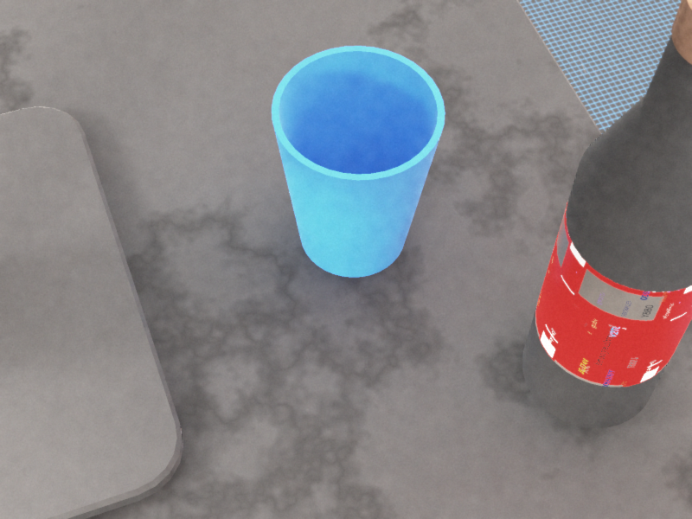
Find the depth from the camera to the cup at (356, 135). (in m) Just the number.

0.566

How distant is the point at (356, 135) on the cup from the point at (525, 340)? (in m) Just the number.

0.123

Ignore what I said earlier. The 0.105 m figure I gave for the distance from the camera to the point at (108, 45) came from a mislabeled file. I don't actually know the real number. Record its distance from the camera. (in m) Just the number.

0.648

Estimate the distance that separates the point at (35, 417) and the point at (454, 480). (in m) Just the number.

0.181

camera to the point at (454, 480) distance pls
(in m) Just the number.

0.517

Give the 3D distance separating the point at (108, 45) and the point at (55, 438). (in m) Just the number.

0.233

